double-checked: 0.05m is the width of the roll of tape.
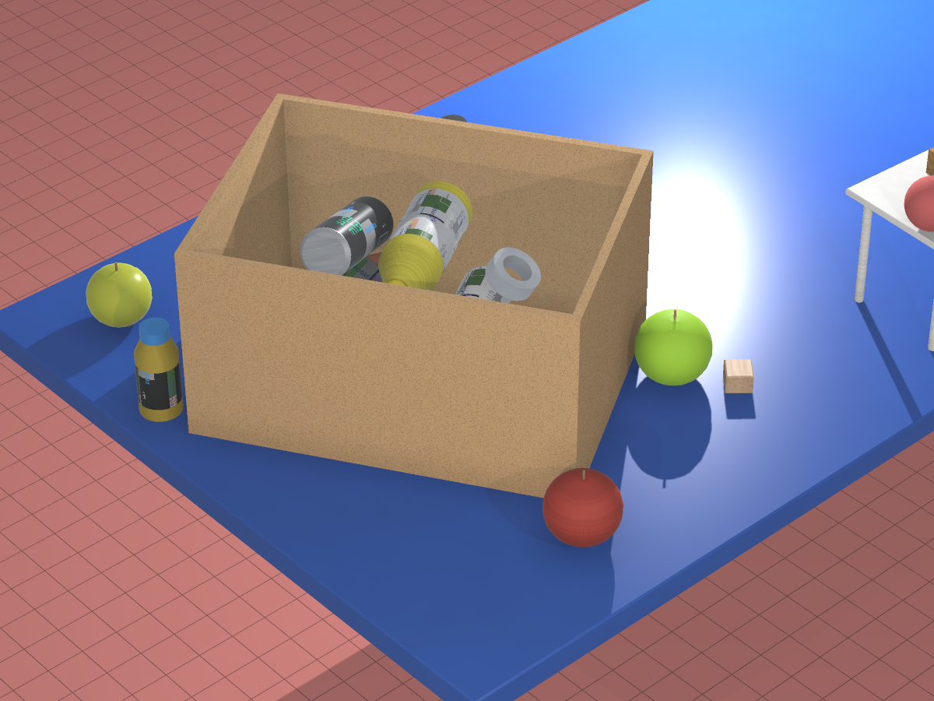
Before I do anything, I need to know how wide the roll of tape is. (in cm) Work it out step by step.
True span = 5.0 cm, as given
No estimate is needed, so the answer is 5.0 cm.
